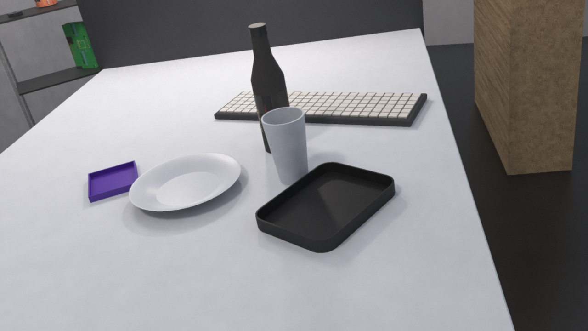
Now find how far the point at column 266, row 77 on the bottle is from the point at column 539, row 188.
165.3 cm

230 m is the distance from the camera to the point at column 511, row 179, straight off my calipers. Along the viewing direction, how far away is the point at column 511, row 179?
It looks closer to 231 cm, so I'd double-check that 230 m.

